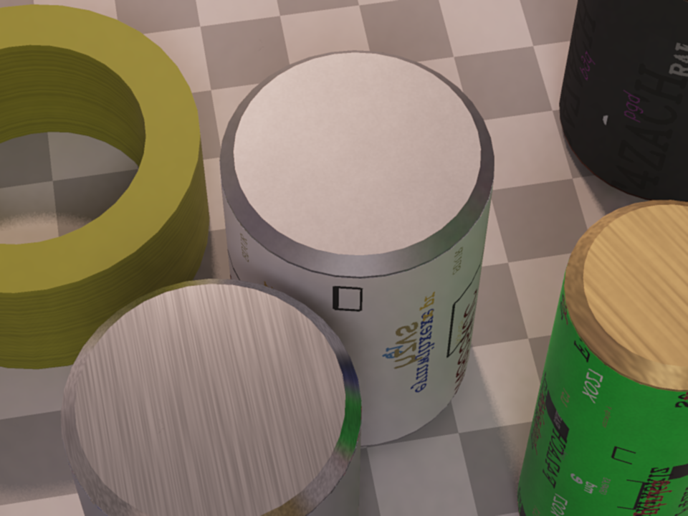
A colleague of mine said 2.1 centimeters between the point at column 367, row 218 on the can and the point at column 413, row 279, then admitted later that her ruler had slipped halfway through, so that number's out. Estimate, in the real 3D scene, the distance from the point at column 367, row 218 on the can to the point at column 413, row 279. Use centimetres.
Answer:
The distance is about 2 centimeters.
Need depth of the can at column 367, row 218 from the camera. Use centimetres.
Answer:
Roughly 45 centimeters from the viewpoint.
